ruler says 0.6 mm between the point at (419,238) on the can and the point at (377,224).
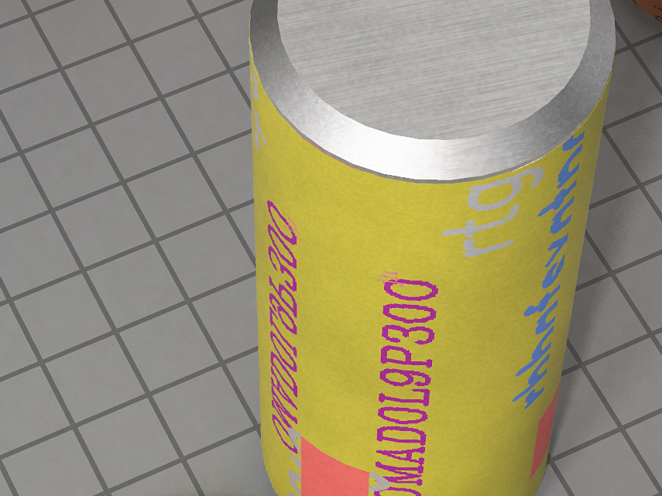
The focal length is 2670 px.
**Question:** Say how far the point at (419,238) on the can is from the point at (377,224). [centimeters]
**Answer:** I think there's been a mix-up: it looks like 0.6 cm, not 0.6 mm.

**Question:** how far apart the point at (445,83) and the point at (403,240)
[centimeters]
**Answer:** 2.5 cm.

